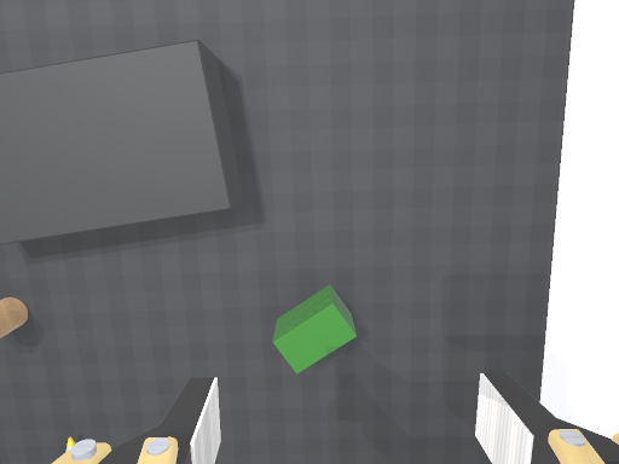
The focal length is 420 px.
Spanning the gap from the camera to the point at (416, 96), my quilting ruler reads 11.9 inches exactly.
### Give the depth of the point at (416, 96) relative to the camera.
11.9 inches

